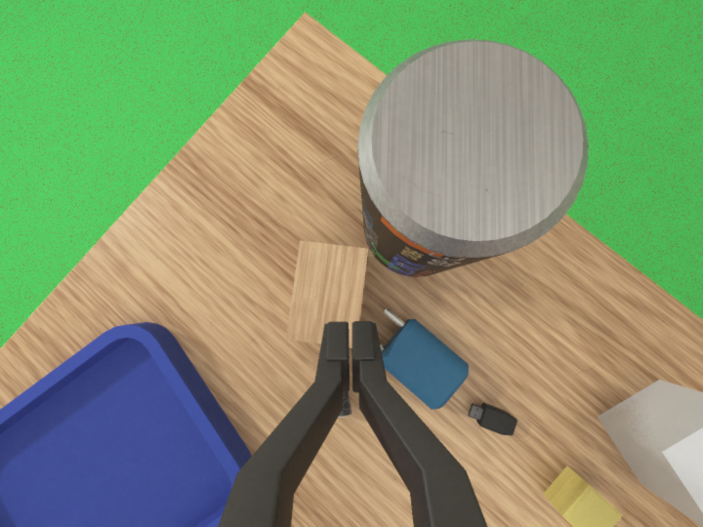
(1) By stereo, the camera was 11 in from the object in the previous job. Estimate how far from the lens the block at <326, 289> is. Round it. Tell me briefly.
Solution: Looks like 7 in.
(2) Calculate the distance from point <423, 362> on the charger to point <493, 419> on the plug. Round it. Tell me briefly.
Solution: I'd say 2 in.
